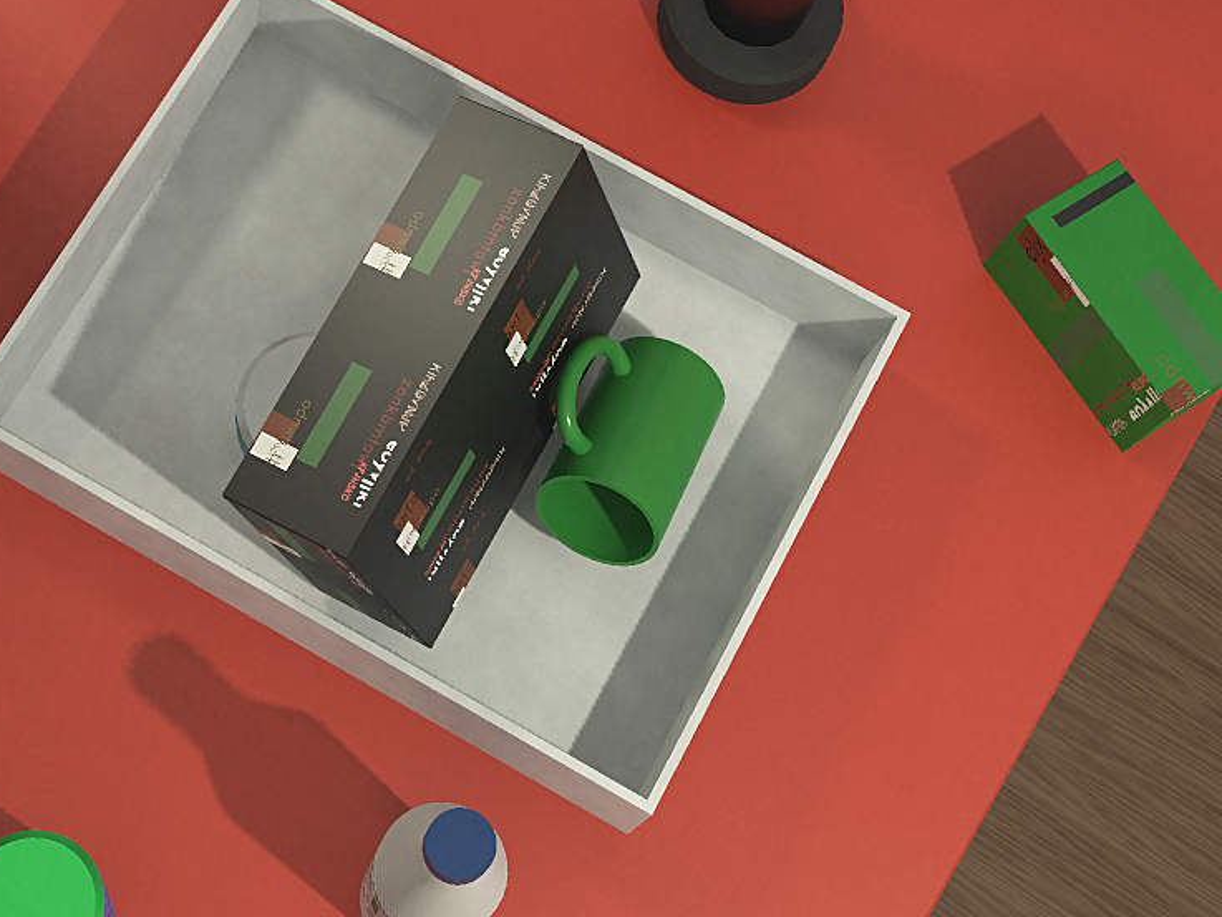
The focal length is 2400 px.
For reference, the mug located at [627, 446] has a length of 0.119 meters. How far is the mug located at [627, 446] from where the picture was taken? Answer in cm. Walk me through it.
Actual size = 11.9 cm (as stated)
Opposite edges: (569, 547), (665, 340)
Size in the image = √((665 − 569)² + (547 − 340)²) = 228 px
Distance = focal length × actual size ÷ size in the image = 2400 × 11.9 ÷ 228 = 125.3 cm
